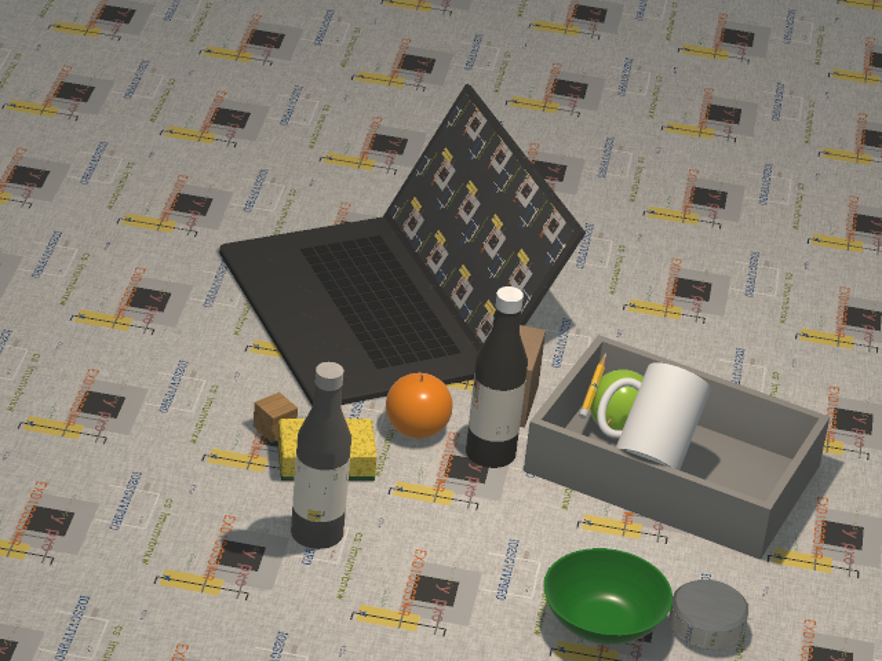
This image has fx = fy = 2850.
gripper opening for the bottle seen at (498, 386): 0.06 meters.
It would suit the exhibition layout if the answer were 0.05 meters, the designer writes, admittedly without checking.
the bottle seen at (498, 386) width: 0.06 meters.
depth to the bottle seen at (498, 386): 3.28 meters.
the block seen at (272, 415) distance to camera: 3.34 meters.
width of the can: 0.08 meters.
